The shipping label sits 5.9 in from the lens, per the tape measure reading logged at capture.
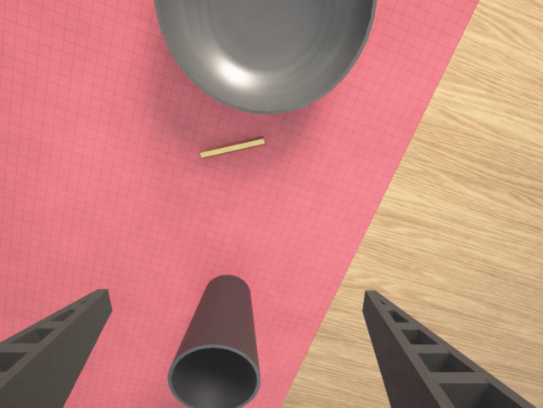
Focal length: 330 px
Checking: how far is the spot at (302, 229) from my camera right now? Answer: roughly 13.6 in
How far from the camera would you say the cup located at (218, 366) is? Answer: roughly 12.3 in
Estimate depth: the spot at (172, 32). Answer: roughly 9.9 in
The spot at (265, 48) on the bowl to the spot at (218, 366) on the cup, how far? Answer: roughly 11.6 in
